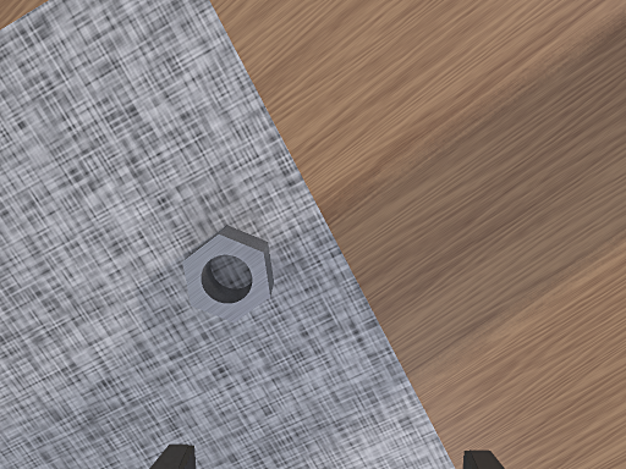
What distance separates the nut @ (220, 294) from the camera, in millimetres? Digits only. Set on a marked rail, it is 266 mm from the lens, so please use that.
266
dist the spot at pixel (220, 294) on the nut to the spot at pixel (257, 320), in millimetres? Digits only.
32
